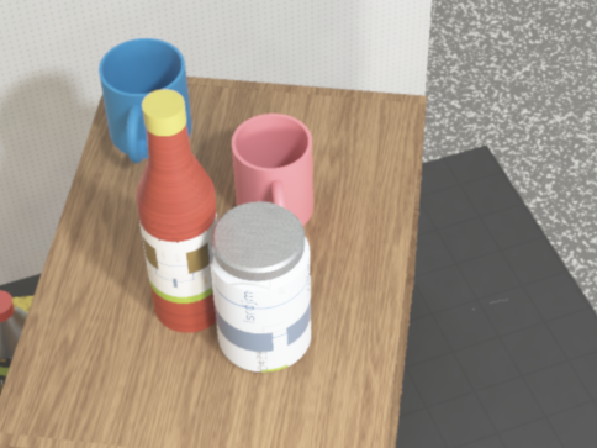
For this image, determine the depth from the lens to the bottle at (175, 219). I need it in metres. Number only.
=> 1.012
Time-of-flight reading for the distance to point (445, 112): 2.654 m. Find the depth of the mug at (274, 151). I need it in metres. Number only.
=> 1.199
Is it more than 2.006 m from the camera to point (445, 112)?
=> yes
